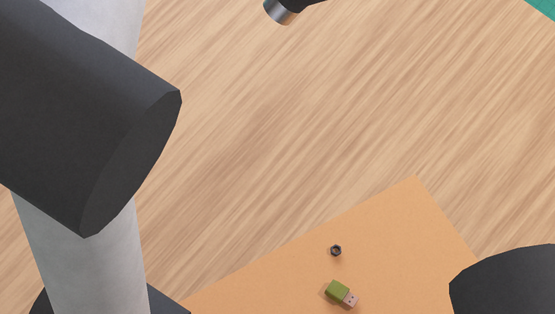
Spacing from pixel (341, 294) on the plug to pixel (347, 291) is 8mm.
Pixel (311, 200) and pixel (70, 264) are 693mm apart.
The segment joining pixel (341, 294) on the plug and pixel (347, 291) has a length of 8mm.
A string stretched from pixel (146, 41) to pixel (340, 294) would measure 415mm.
